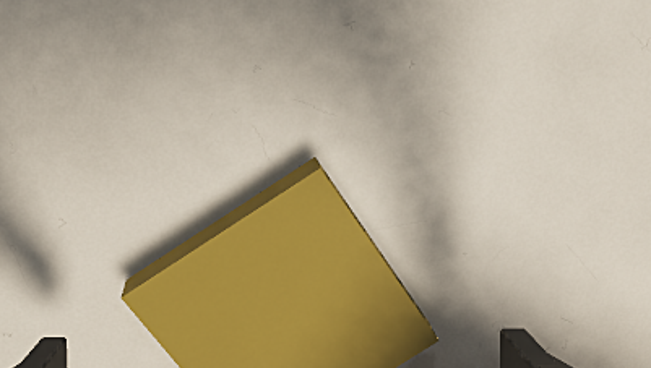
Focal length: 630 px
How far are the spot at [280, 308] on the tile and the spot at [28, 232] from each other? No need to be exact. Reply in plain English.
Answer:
The direct distance between the spot at [280, 308] on the tile and the spot at [28, 232] works out to 6 cm.
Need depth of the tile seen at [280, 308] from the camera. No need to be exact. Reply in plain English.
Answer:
The camera is separated from the tile seen at [280, 308] by 14 cm.
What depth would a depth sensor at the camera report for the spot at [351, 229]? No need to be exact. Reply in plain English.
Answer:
The spot at [351, 229] sits 14 cm from the camera.
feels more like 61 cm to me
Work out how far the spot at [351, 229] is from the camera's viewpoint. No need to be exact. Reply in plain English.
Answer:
Relative to the camera, the spot at [351, 229] sits at a depth of 14 cm.
